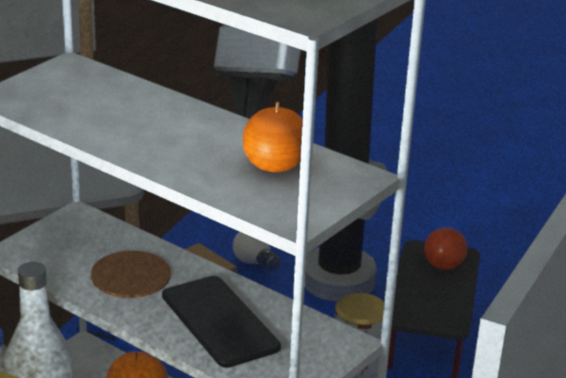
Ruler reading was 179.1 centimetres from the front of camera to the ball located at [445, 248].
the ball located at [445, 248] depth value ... 179.1 centimetres.
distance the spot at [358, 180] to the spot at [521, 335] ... 28.2 centimetres.
